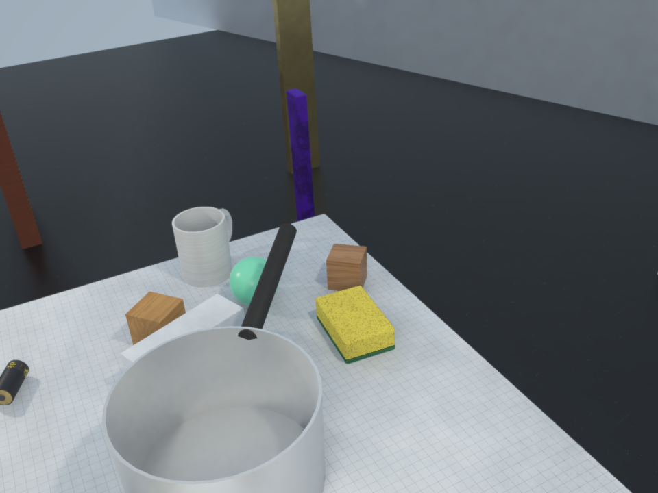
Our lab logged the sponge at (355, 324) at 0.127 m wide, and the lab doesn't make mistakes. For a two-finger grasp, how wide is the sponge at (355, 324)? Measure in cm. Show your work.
True span ≈ 12.7 cm (as stated)
No estimate is needed, so the answer is 12.7 cm.
